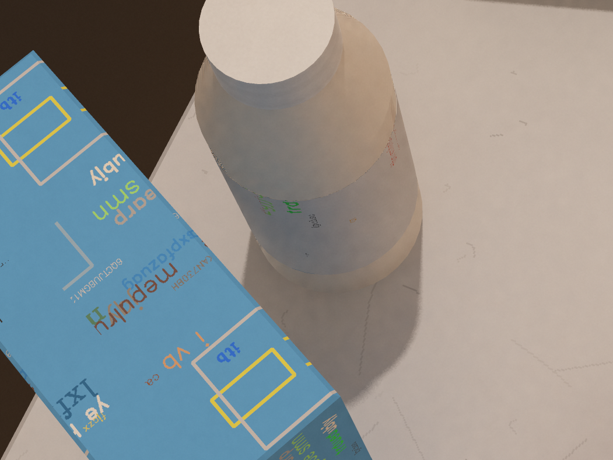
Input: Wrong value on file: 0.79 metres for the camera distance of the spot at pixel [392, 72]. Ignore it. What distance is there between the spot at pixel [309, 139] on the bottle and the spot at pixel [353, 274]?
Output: Around 0.077 metres.
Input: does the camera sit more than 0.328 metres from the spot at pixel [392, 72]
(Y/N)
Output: Y.
